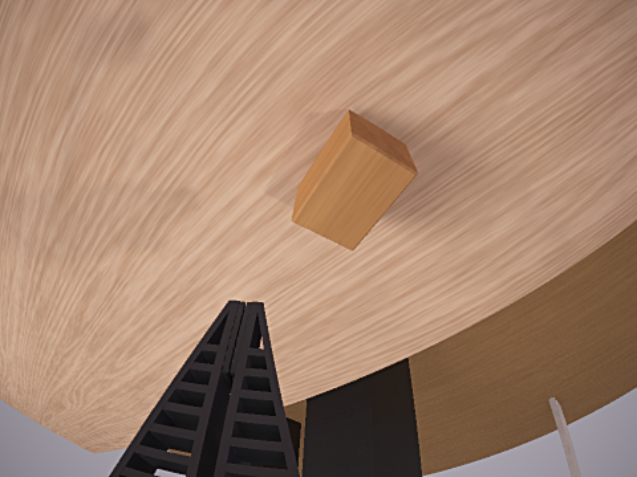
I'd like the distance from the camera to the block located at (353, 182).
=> About 186 mm
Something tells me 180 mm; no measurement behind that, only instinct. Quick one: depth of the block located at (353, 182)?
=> About 186 mm
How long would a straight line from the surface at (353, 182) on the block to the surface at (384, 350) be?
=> About 241 mm
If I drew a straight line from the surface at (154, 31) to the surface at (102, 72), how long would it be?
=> About 51 mm
